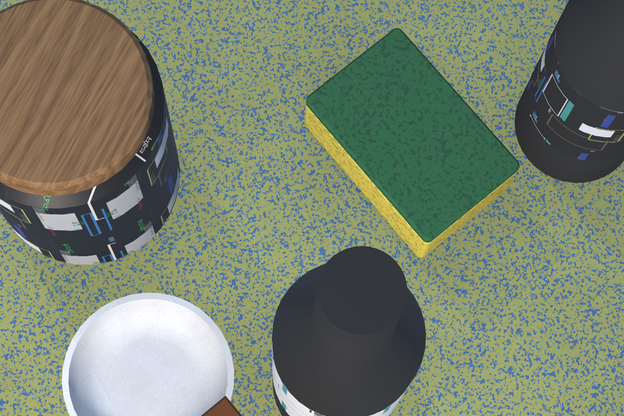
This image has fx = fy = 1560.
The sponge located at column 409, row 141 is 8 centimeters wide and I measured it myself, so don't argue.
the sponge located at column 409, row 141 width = 8 centimeters
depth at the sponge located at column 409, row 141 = 88 centimeters
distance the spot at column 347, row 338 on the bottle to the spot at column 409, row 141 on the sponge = 27 centimeters
